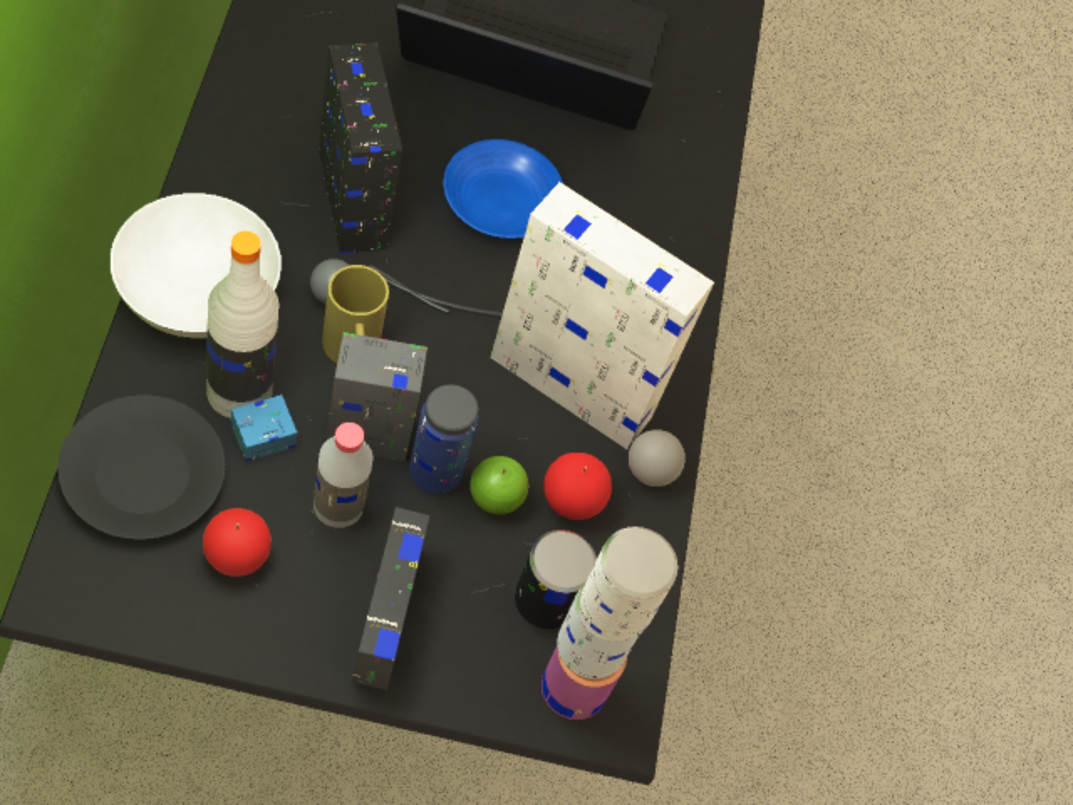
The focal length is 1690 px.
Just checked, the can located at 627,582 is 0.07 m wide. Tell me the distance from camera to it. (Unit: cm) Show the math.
Physical size ≈ 7.0 cm (your figure)
Endpoints: (594, 566), (661, 600)
Apparent size = √((661 − 594)² + (600 − 566)²) = 75 px
Distance = focal length × physical size ÷ apparent size = 1690 × 7.0 ÷ 75 = 157.7 cm
